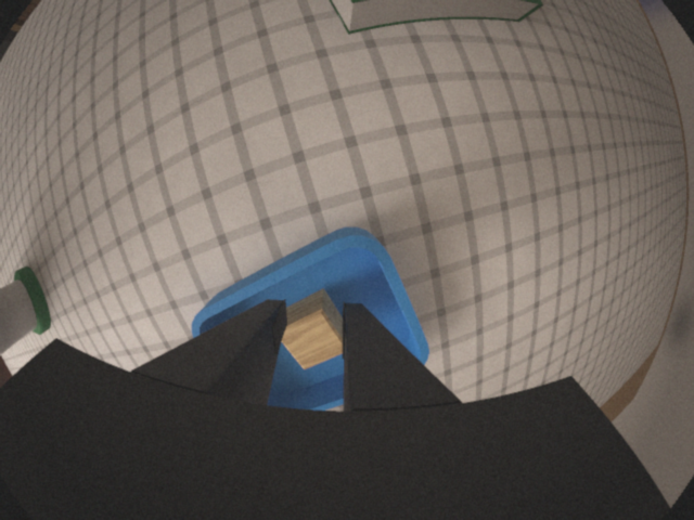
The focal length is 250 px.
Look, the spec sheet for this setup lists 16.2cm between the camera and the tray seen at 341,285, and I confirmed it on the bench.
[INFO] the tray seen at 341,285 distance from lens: 16.2cm.
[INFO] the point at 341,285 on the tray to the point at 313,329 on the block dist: 3.8cm.
